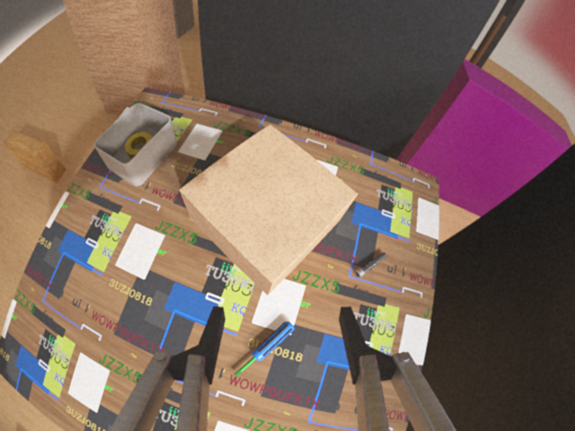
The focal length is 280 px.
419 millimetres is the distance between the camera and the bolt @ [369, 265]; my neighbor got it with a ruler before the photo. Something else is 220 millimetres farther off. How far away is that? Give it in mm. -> 639
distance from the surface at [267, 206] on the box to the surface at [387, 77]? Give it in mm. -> 563
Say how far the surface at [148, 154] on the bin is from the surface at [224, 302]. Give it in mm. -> 269
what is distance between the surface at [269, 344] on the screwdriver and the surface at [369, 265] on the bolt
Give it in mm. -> 194
